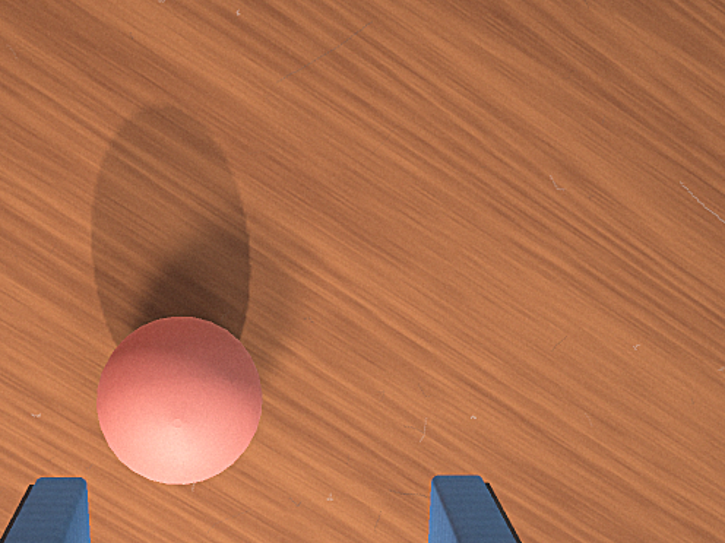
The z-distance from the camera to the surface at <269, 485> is 12.1 inches.
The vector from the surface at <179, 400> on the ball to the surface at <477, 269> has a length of 5.2 inches.
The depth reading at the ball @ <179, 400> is 9.4 inches.
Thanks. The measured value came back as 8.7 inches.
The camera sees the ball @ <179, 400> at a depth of 8.7 inches.
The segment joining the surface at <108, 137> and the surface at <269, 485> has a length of 5.3 inches.
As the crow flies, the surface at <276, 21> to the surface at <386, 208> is 3 inches.
